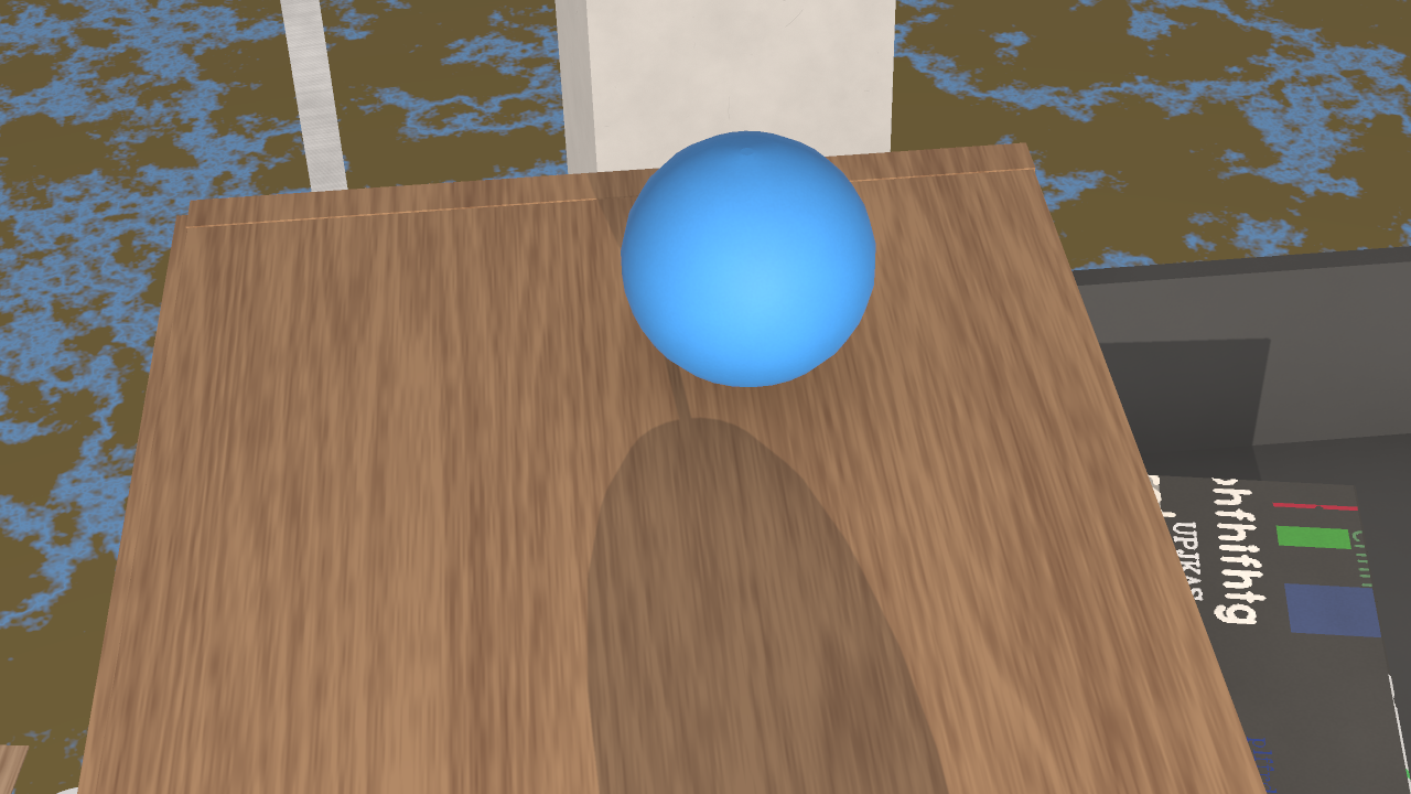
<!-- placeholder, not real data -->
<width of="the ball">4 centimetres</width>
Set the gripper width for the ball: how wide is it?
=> 6 centimetres
